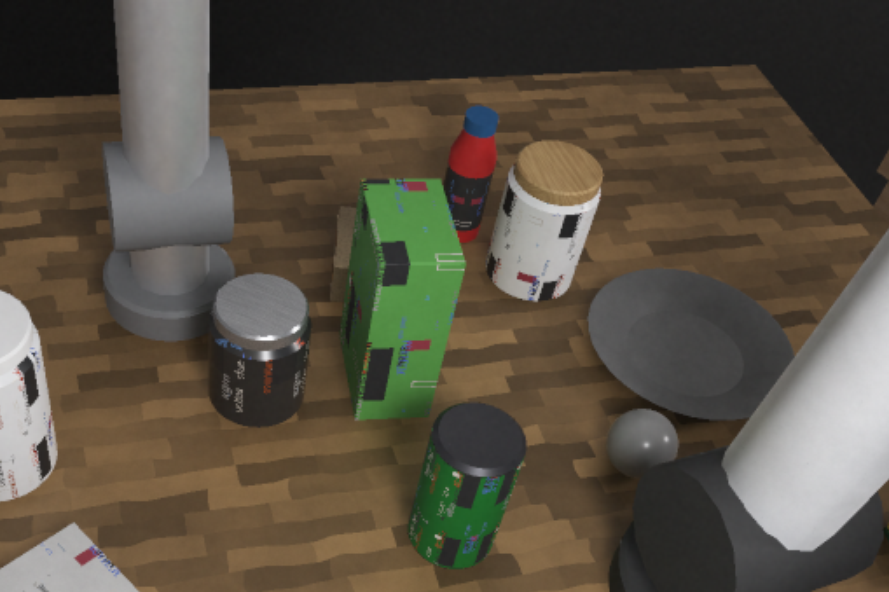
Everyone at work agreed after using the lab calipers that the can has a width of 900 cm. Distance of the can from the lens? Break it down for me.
900 cm can't be right, so I'll go by the picture.
True span: about 6.2 cm
Opposite edges: (421, 471), (507, 500)
Apparent span = sqrt((507 - 421)^2 + (500 - 471)^2) = 91 px
Focal length: about 1090 px
Depth = focal length * true span / apparent span = 1090 * 6.2 / 91 = 74.3 cm
